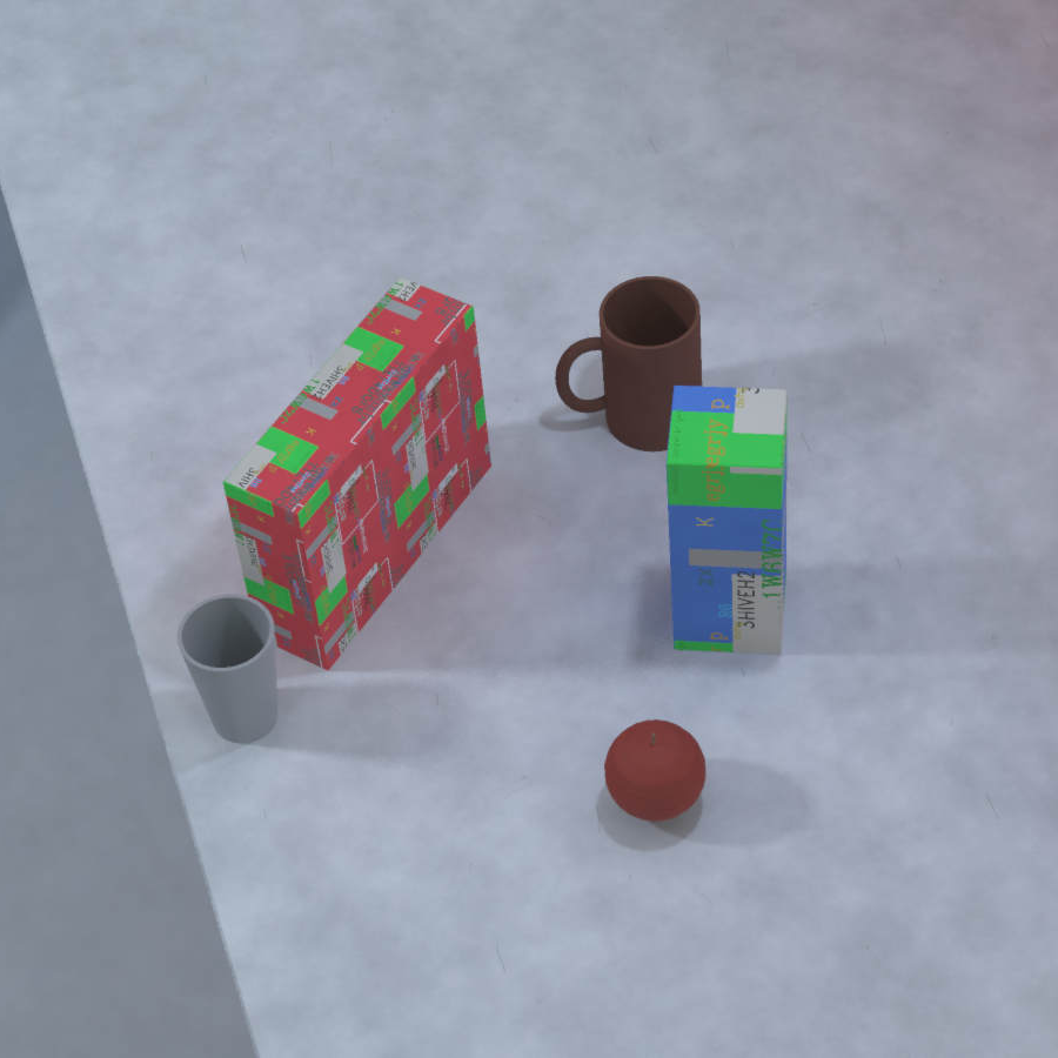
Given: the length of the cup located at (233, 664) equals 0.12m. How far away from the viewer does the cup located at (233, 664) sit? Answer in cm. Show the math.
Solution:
Real size = 12.0 cm, as given
Opposite edges: (224, 595), (231, 741)
Size in the image = sqrt((231 - 224)^2 + (741 - 595)^2) = 146 px
Focal length ≈ 2940 px
Distance = focal length * real size / size in the image = 2940 * 12.0 / 146 = 241.6 cm
